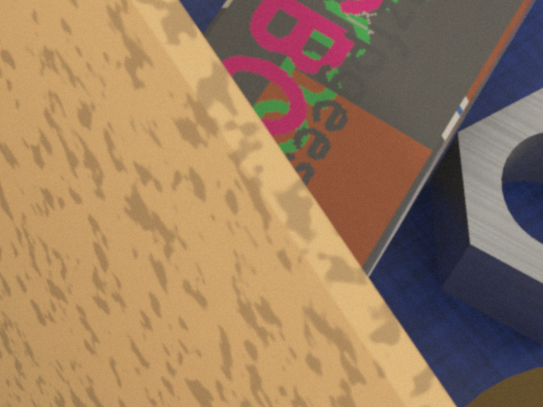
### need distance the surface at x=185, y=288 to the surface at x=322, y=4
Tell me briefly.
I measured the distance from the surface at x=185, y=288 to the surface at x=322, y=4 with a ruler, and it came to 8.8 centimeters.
Straight-line distance, the surface at x=185, y=288 to the surface at x=322, y=4: 8.8 centimeters.

